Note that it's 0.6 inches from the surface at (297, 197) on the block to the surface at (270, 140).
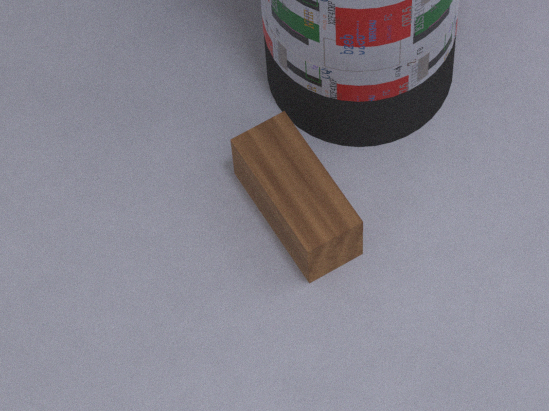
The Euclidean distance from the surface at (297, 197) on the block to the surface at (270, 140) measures 0.6 inches.
